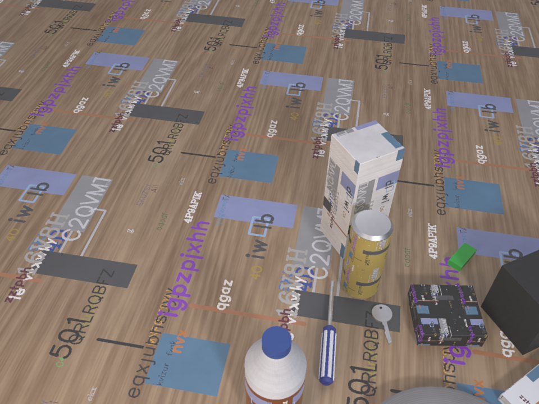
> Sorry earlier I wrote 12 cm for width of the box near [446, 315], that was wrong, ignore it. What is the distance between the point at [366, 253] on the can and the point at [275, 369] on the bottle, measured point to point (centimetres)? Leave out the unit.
21.2
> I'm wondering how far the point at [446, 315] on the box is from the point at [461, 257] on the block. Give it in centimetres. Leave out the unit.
12.4
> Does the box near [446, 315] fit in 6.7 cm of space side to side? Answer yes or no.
no
